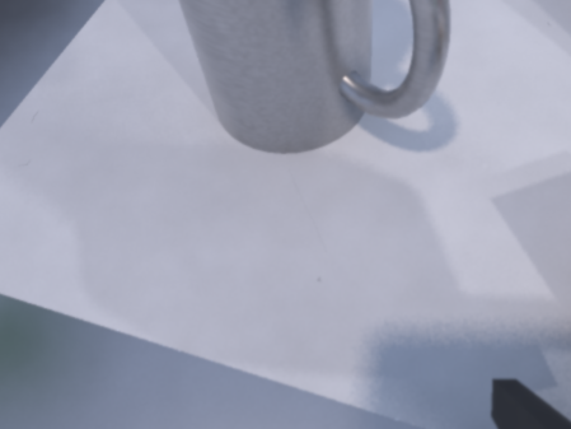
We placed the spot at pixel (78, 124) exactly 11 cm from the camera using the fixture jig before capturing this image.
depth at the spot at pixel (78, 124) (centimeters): 11
